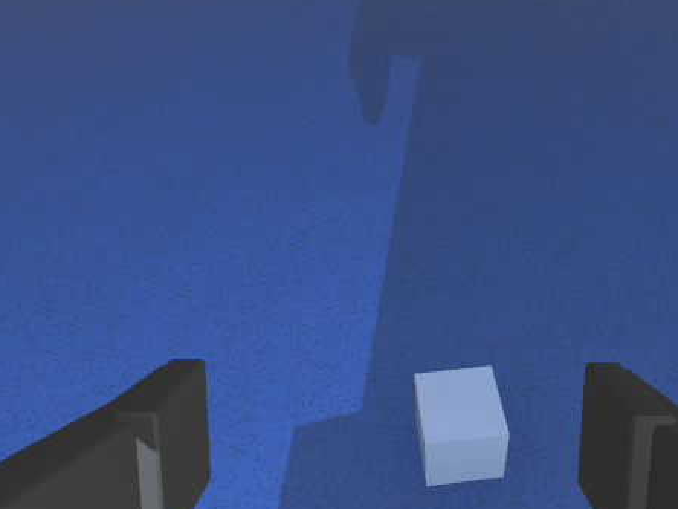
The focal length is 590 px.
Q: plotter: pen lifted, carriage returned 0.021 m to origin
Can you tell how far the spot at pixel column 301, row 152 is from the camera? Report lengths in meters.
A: 0.405
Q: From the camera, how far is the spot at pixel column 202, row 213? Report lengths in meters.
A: 0.364
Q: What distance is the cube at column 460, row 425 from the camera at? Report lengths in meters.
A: 0.203
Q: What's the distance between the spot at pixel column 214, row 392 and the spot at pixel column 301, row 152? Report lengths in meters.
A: 0.193
